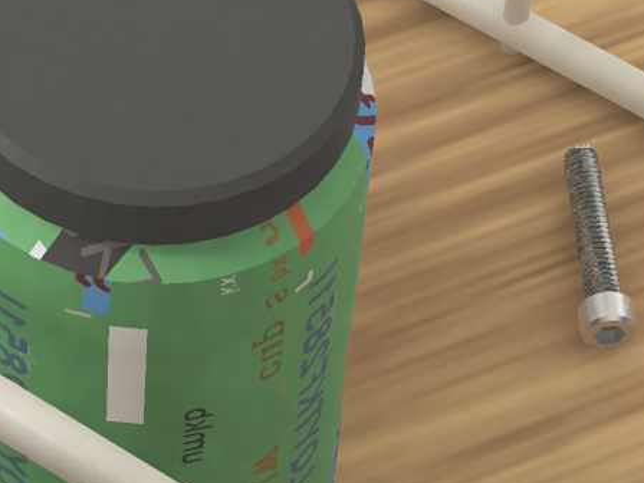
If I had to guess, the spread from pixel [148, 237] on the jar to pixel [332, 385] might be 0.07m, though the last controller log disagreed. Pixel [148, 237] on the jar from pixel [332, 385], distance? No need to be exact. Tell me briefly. Around 0.08m, point to point.
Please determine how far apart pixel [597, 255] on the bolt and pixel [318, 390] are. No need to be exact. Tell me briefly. I'd say 0.13m.
